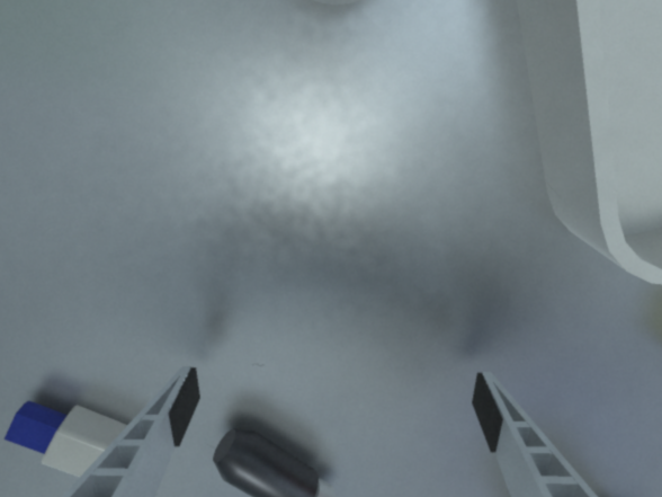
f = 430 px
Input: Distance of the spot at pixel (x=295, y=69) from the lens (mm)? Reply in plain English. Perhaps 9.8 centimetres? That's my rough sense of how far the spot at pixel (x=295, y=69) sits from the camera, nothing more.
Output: The depth of the spot at pixel (x=295, y=69) is 122 millimetres.
